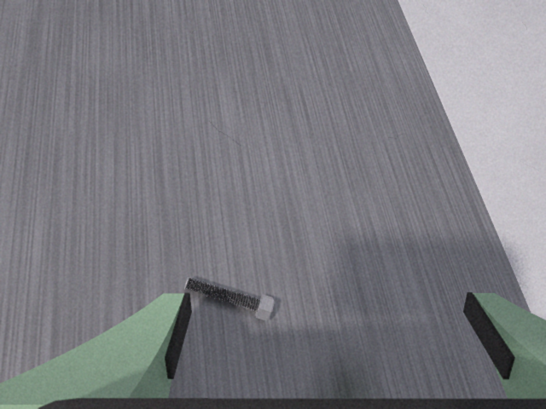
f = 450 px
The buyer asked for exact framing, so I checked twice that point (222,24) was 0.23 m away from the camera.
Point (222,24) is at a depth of 0.23 m.
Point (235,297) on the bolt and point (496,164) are 0.162 m apart.
